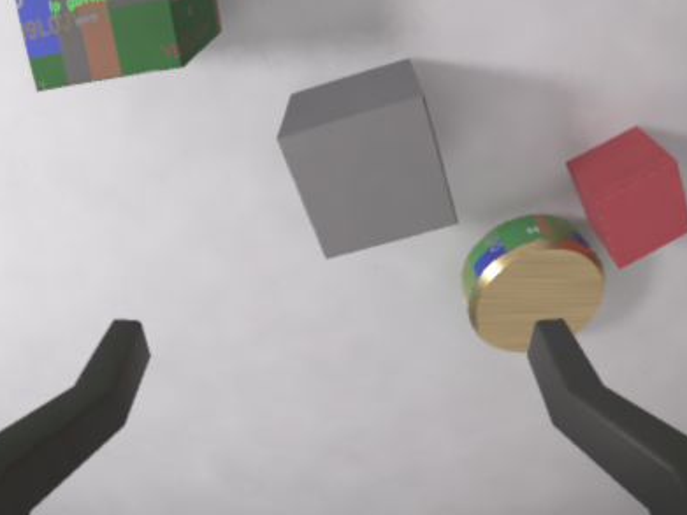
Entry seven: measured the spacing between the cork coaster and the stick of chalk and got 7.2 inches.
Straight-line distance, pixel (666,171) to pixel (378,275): 7 inches.
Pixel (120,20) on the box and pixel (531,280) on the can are 9.5 inches apart.
